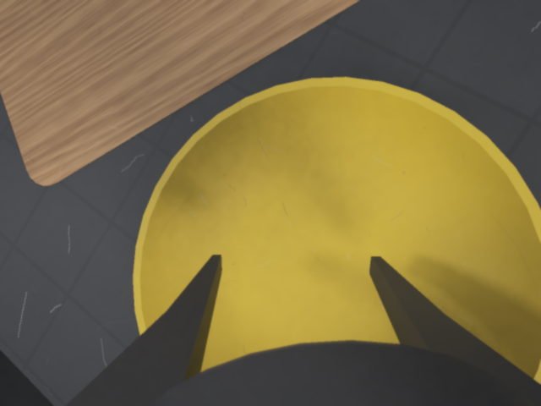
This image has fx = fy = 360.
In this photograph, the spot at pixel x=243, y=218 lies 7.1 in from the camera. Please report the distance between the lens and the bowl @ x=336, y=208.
Depth: 6.7 in.
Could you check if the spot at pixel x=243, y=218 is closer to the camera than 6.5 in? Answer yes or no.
No
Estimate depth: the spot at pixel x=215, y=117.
That's 6.1 in.
